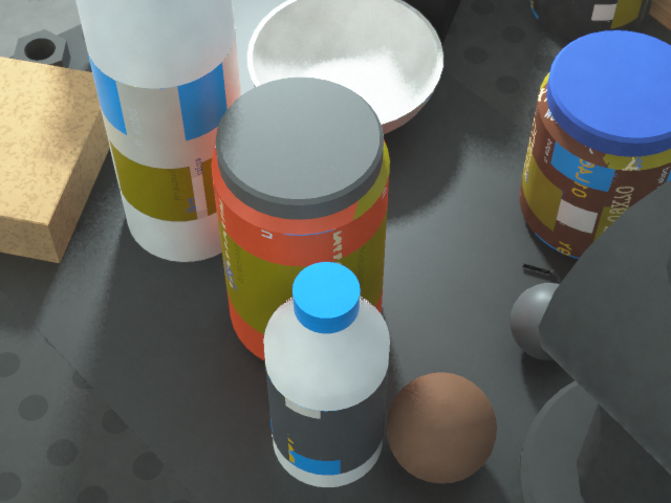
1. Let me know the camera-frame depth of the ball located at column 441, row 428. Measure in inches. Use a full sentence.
Measured from the camera, the ball located at column 441, row 428 is 23.8 in away.
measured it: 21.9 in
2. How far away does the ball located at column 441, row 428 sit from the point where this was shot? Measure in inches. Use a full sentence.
The ball located at column 441, row 428 is at a depth of 21.9 in.
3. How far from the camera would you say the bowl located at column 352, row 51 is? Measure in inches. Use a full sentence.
The z-distance from the camera to the bowl located at column 352, row 51 is 29.6 in.
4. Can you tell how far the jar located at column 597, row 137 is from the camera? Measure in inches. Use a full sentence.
The range from the camera to the jar located at column 597, row 137 is 23.3 in.
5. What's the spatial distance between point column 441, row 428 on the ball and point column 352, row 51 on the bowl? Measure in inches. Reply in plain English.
Straight-line distance, point column 441, row 428 on the ball to point column 352, row 51 on the bowl: 11.2 in.
